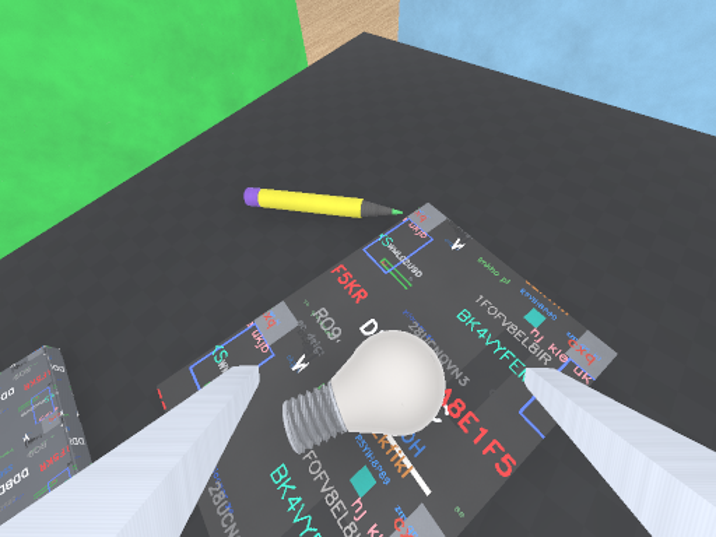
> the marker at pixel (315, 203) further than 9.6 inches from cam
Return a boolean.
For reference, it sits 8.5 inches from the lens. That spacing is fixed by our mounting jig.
false
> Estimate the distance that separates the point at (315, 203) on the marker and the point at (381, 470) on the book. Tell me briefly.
6.8 inches
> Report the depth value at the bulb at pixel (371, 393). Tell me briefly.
The camera is 4.2 inches from the bulb at pixel (371, 393).
